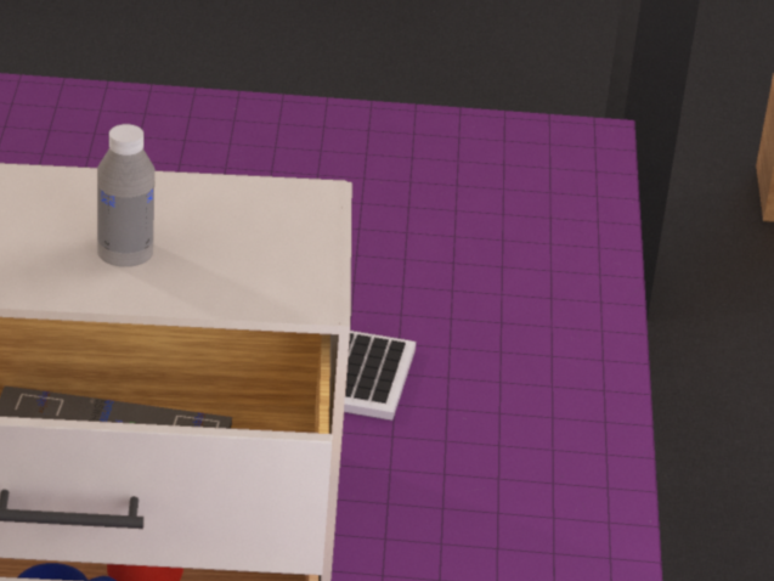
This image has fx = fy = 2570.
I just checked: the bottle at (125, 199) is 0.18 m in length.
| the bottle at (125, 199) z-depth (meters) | 3.12 |
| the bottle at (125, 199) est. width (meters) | 0.07 |
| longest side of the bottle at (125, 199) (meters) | 0.18 |
